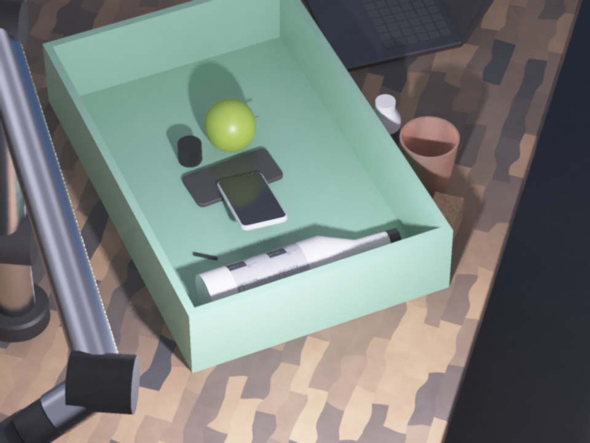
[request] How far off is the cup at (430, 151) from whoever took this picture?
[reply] Approx. 3.47 meters
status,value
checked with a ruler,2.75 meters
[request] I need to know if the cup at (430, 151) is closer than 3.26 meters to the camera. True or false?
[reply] True
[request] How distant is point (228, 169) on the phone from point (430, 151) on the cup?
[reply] Approx. 0.24 meters
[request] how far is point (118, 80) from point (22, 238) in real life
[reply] Approx. 0.44 meters
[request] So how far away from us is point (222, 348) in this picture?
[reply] Approx. 2.56 meters
